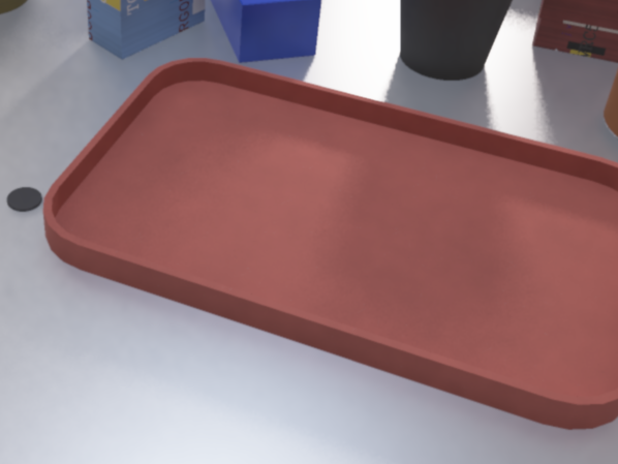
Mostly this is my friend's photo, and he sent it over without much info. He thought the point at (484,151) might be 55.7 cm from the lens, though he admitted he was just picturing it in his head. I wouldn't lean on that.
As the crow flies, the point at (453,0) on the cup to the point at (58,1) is 29.3 cm.
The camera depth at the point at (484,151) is 64 cm.
